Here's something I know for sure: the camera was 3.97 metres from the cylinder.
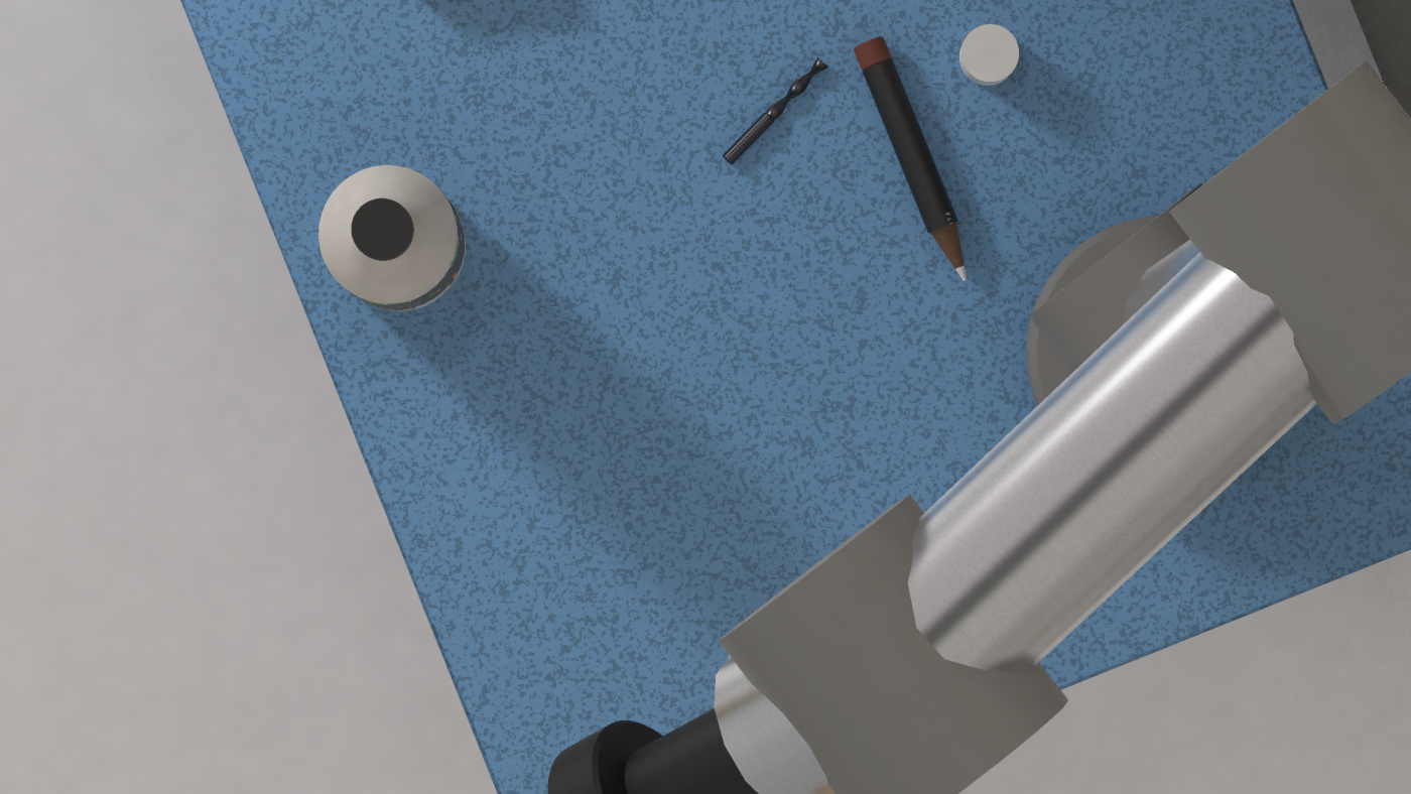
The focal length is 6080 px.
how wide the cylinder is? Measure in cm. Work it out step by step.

Depth = 397.0 cm (your figure)
Opposite edges: (963, 42), (1014, 67)
Span in the image = √((1014 − 963)² + (67 − 42)²) = 57 px
Physical span = depth × span in the image / focal length = 397.0 × 57 / 6080 = 3.7 cm
